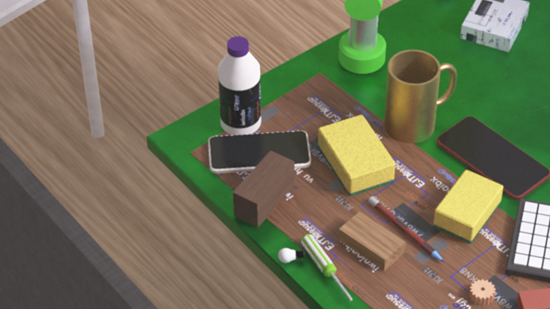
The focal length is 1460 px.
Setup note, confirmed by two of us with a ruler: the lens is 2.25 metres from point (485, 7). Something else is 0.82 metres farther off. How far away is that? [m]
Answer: 3.07 metres.
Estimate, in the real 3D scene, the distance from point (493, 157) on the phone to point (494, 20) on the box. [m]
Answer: 0.27 metres.
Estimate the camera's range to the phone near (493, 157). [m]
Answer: 2.06 metres.
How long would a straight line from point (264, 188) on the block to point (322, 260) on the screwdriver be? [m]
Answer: 0.13 metres.
